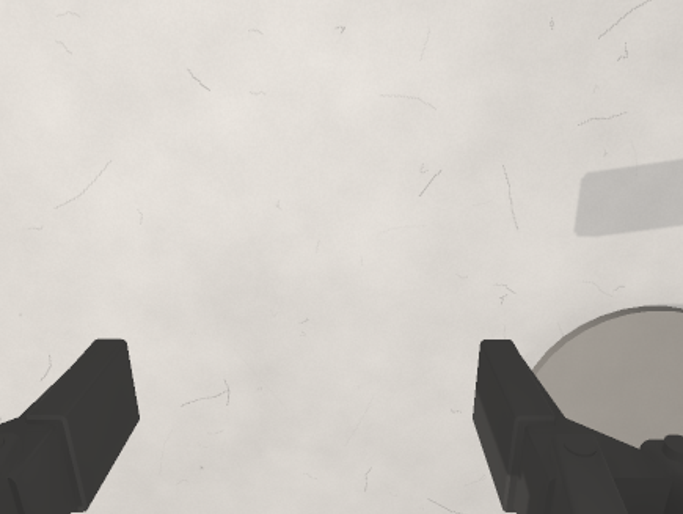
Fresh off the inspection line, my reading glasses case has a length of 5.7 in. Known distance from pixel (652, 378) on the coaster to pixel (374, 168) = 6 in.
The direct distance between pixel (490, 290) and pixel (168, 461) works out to 7 in.
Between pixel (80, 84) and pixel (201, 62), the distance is 2 in.
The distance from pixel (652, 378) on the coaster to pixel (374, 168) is 6 in.
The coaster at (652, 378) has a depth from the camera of 9 in.
